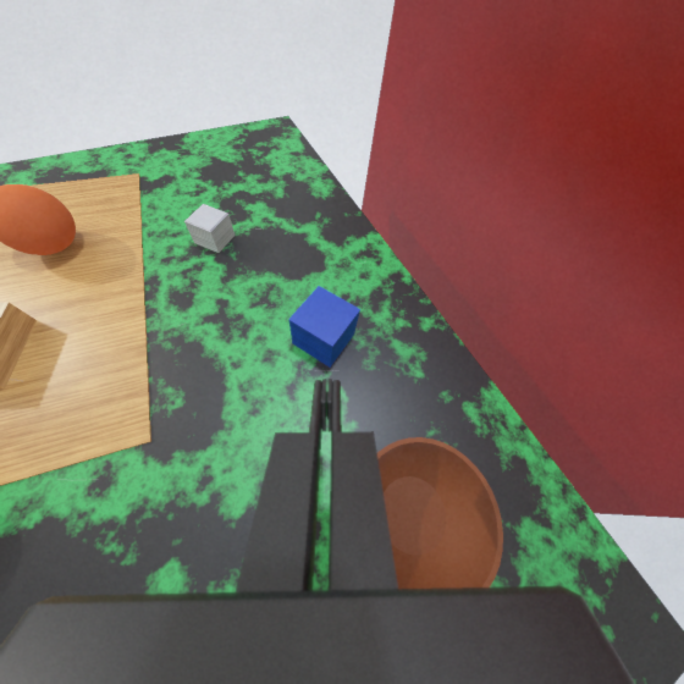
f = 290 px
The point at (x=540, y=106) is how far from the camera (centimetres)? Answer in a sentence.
The depth of the point at (x=540, y=106) is 28.5 cm.
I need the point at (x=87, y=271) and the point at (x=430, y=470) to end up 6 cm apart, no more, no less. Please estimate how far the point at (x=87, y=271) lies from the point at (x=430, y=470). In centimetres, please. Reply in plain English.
Straight-line distance, the point at (x=87, y=271) to the point at (x=430, y=470): 34 cm.
